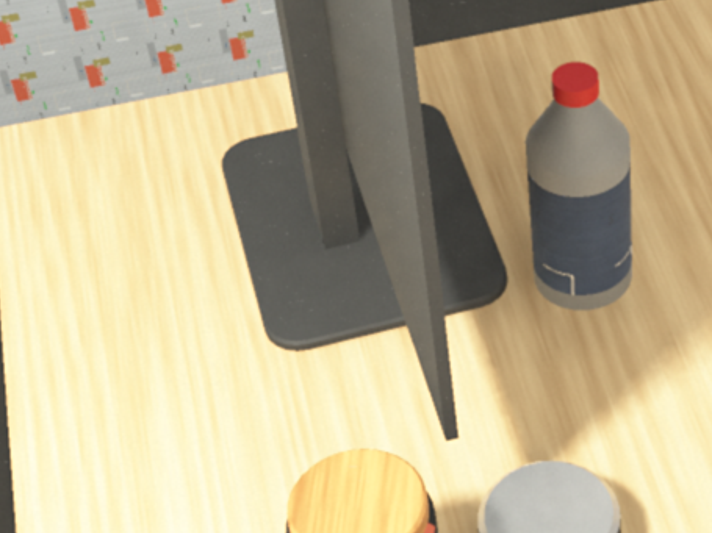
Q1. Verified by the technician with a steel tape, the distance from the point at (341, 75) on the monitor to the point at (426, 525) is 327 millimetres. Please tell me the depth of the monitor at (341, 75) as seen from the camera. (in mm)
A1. That's 1265 millimetres.

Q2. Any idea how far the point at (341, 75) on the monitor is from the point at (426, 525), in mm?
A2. Straight line: 327 millimetres.

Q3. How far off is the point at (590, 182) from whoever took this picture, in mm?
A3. 1263 millimetres from the camera.

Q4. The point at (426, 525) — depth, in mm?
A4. It's 1099 millimetres away.

